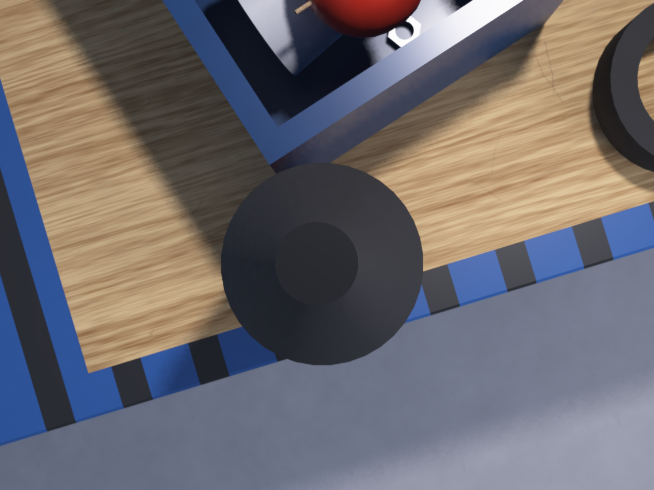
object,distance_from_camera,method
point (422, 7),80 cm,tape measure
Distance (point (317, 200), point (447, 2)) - 36 cm
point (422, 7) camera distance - 80 cm
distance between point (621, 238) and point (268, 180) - 37 cm
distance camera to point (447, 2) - 80 cm
